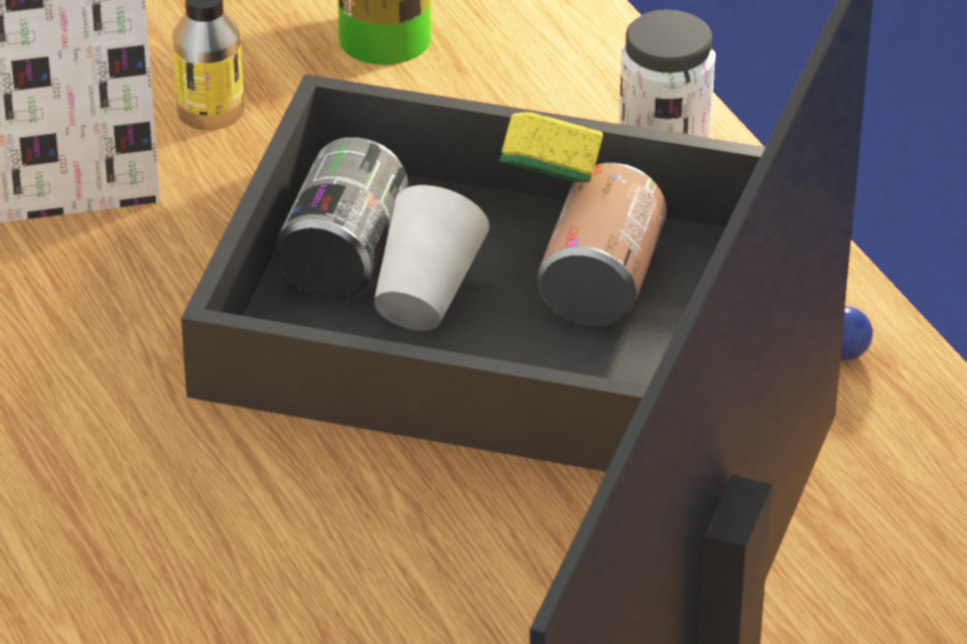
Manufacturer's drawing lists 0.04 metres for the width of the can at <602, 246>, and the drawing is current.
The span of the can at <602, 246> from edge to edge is 0.04 metres.
